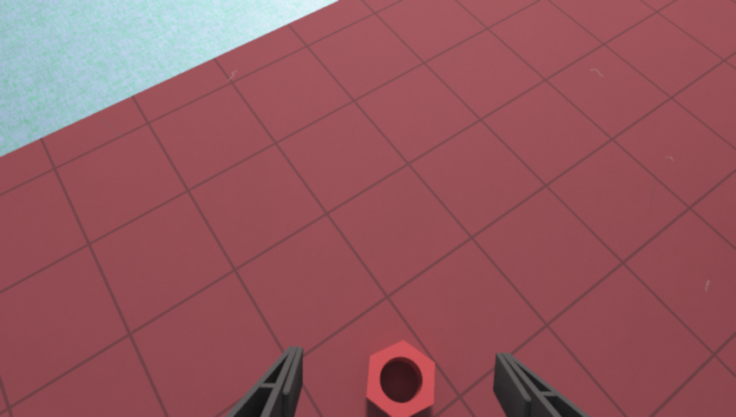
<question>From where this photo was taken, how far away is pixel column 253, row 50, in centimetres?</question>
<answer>25.9 cm</answer>
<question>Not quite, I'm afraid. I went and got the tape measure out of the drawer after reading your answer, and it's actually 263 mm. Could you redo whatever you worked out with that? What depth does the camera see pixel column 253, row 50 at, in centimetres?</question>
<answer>26.3 cm</answer>
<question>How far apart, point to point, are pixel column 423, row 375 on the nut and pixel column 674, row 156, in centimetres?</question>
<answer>18.3 cm</answer>
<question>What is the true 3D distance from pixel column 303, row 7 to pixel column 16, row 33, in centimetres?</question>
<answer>84.4 cm</answer>
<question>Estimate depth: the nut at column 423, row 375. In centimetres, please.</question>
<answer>17.1 cm</answer>
